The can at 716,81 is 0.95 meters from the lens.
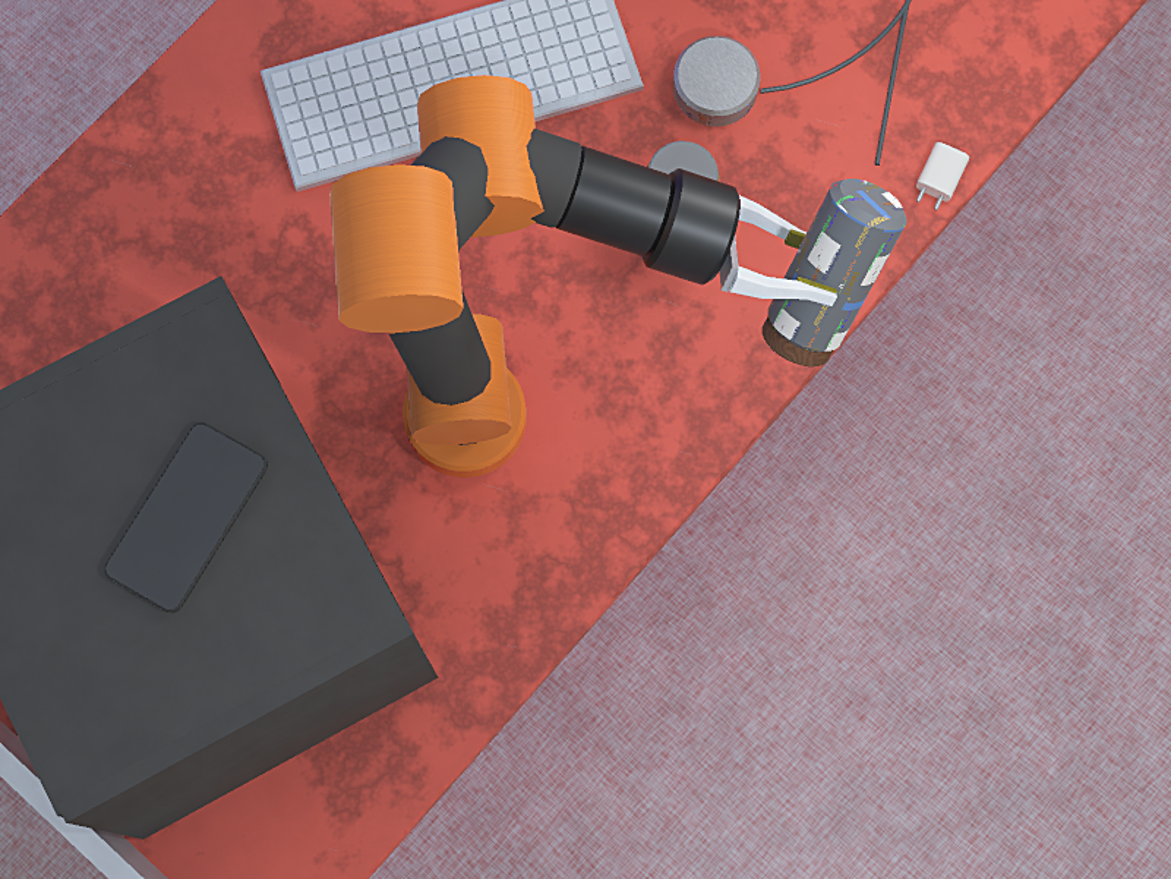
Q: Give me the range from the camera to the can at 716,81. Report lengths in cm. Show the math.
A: Depth ≈ 95.0 cm (as stated)
There's nothing to calculate: the depth is 95.0 cm.
